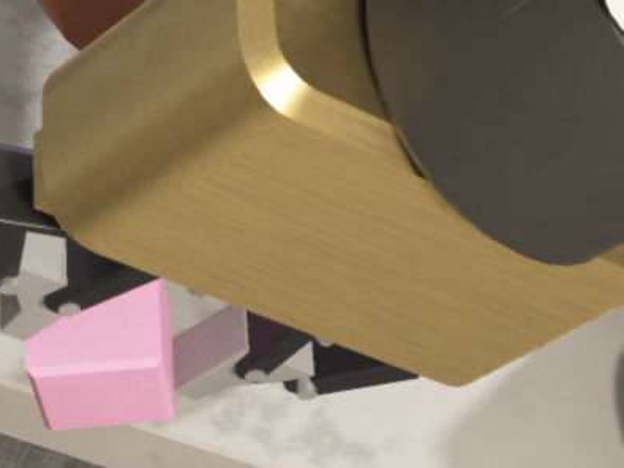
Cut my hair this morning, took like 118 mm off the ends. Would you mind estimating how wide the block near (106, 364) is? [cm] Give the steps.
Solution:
Distance from the camera ≈ 50.3 cm
Edges: (25, 361), (171, 349)
Size in pixels = sqrt((171 - 25)^2 + (361 - 349)^2) = 146 px
Focal length ≈ 2400 px
Actual size = distance from the camera * size in pixels / focal length = 50.3 * 146 / 2400 = 3.1 cm
